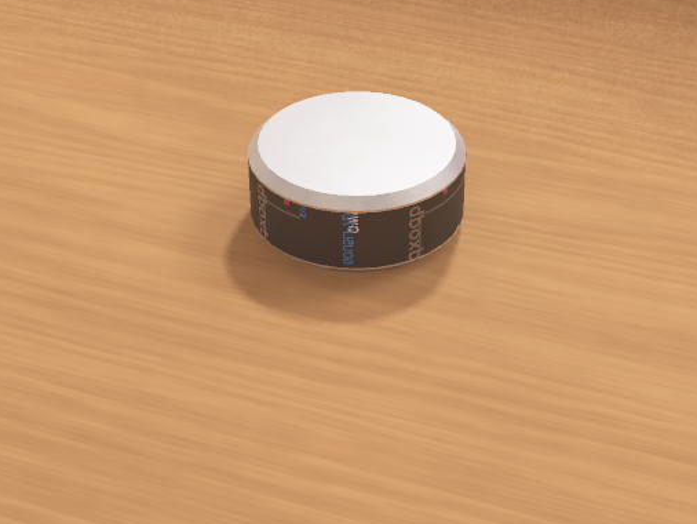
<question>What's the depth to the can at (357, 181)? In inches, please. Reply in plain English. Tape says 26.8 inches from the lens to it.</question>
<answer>The depth is 26.8 inches.</answer>
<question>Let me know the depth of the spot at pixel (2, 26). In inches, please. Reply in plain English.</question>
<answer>That's 35 inches.</answer>
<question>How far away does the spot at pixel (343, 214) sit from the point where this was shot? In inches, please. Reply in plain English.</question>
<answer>26.5 inches.</answer>
